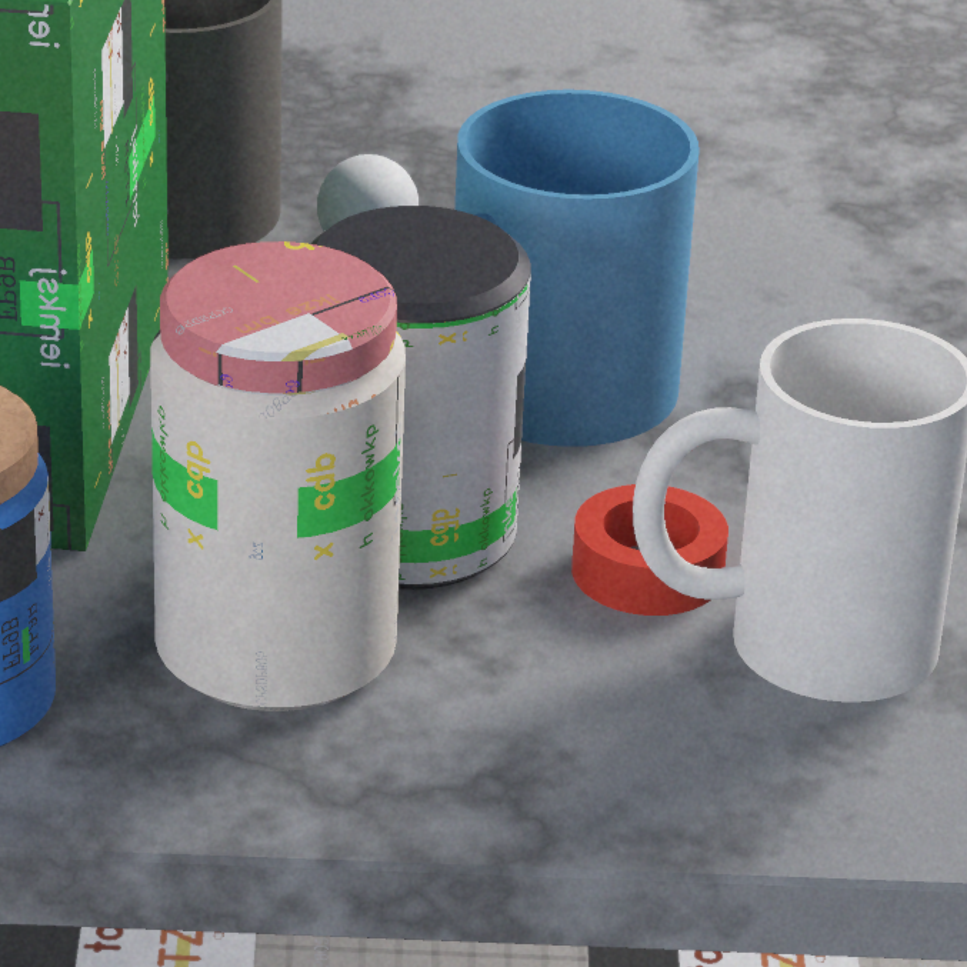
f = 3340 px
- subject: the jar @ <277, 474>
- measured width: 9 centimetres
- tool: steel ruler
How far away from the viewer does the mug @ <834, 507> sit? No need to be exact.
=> 121 centimetres
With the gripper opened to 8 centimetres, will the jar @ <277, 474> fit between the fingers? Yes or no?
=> no
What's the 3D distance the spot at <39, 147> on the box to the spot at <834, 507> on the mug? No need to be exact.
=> 32 centimetres
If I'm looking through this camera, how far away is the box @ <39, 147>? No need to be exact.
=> 125 centimetres
